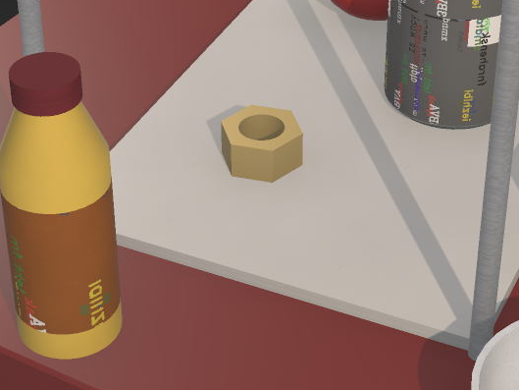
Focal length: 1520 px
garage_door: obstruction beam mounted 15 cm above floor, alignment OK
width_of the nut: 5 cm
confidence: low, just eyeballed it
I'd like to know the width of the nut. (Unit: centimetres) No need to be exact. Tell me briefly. 4 cm
